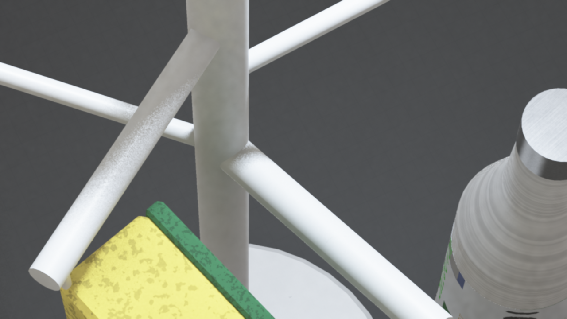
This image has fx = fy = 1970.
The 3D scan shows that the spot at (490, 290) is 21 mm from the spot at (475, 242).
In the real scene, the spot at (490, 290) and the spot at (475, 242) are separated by 21 mm, point to point.
